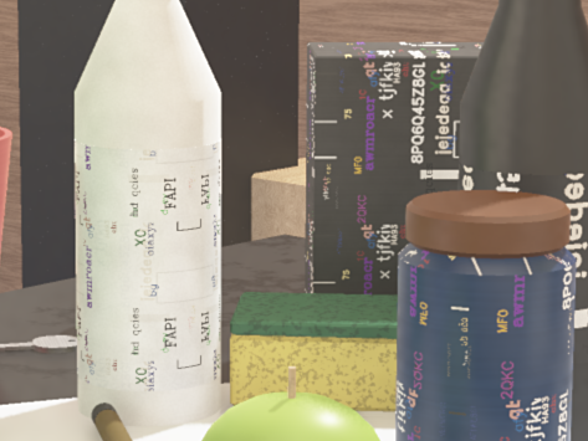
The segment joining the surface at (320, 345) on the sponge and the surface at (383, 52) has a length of 14.5cm.
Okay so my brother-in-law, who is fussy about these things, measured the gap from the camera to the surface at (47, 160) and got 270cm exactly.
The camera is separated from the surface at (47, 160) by 270cm.
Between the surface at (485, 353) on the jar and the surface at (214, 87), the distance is 19.7cm.
